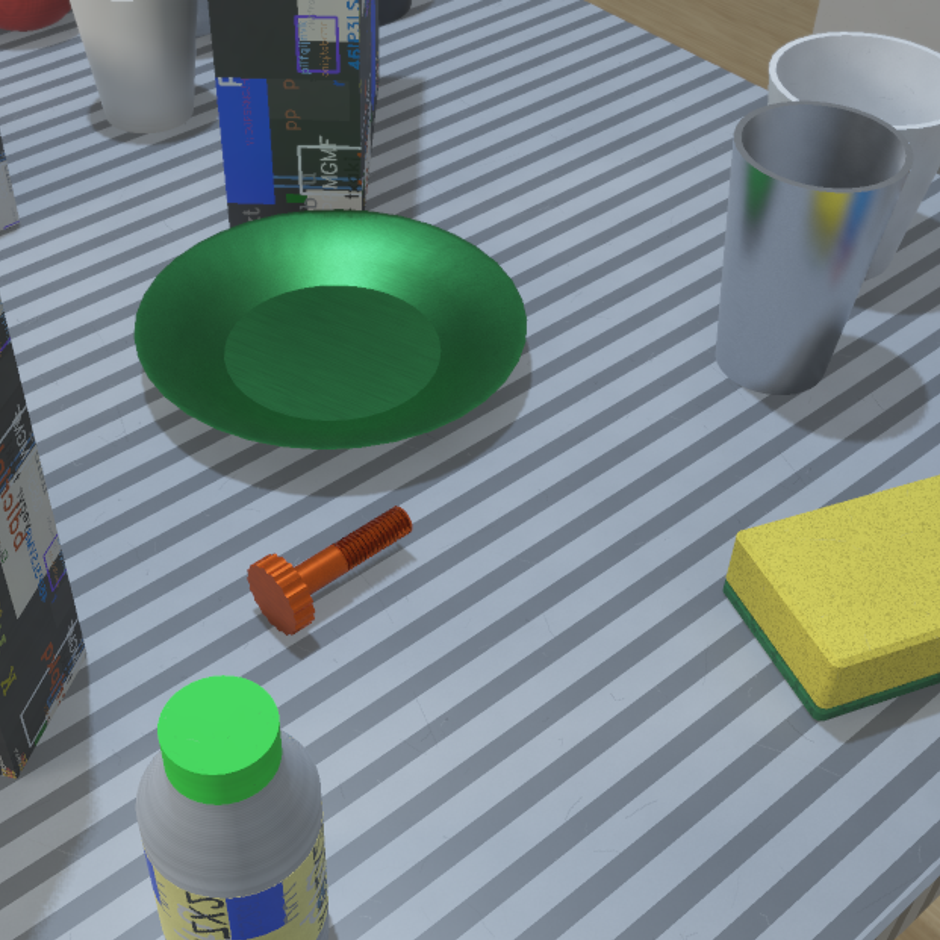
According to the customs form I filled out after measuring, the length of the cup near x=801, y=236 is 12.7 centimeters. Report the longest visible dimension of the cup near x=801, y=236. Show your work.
True size ≈ 12.7 cm, as given
There's nothing to calculate: the length is 12.7 cm.
